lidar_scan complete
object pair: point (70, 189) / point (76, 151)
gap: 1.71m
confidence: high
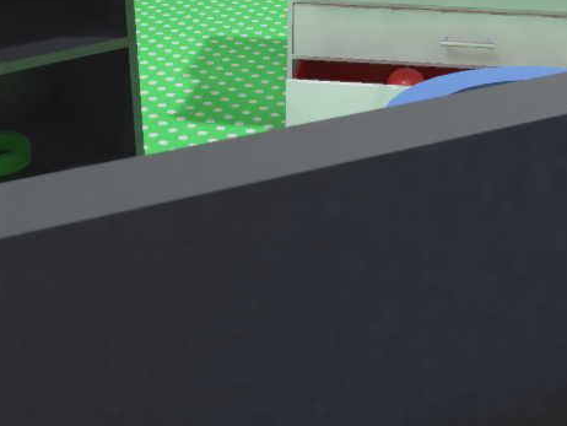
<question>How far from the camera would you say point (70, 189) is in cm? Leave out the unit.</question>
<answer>13.7</answer>
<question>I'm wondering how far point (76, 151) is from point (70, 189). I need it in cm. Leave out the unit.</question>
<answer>171</answer>
